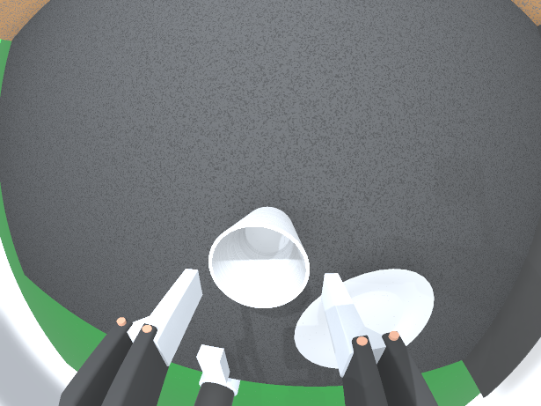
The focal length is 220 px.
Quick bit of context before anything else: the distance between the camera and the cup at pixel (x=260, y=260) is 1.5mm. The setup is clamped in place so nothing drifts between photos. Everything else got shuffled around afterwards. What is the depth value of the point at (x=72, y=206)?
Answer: about 278mm
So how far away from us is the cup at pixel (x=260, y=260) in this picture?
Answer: That 1.5mm doesn't fit this picture. I'd estimate 239mm.
